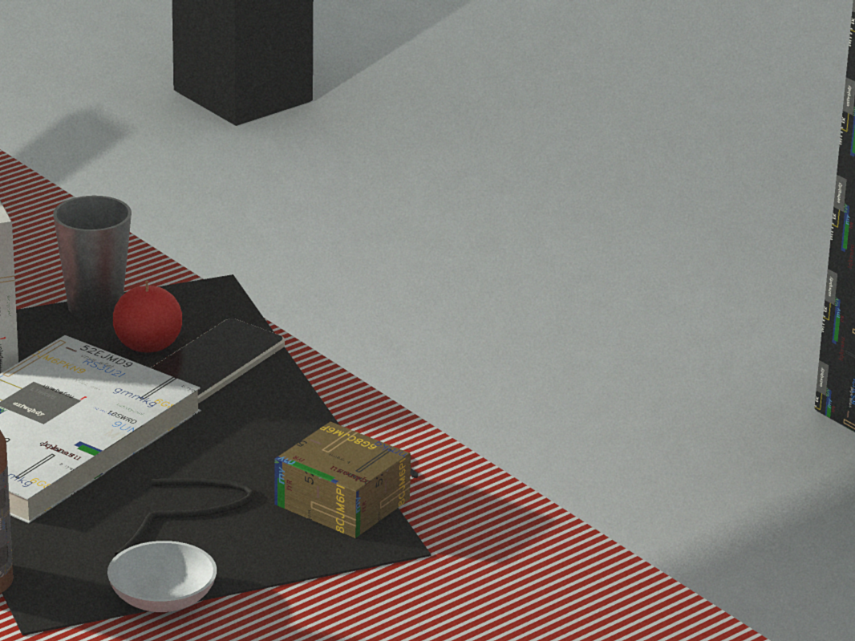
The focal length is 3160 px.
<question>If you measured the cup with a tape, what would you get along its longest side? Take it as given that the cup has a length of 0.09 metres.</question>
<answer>0.09 metres</answer>
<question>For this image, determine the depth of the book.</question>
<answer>2.14 metres</answer>
